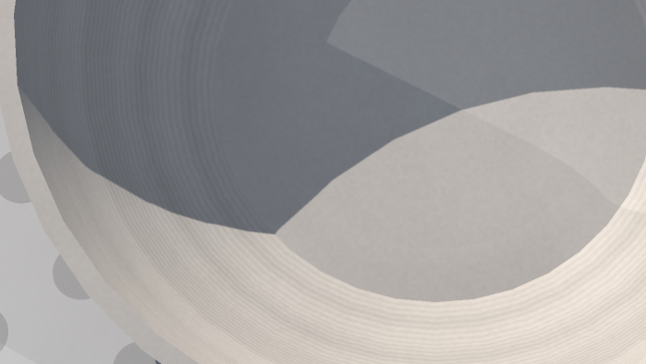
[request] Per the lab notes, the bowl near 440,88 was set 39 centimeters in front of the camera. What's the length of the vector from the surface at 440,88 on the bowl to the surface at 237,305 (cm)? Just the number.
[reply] 4
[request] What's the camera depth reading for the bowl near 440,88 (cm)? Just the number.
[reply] 39
